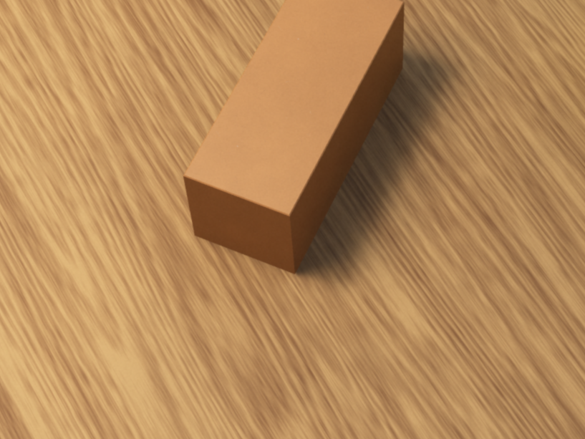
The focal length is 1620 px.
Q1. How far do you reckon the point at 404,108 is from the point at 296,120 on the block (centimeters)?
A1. They're about 7.2 cm apart.

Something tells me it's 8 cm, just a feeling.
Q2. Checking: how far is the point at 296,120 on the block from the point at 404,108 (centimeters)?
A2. I'd say 7.2 cm.

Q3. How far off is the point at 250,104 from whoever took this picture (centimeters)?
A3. 62 cm or so.

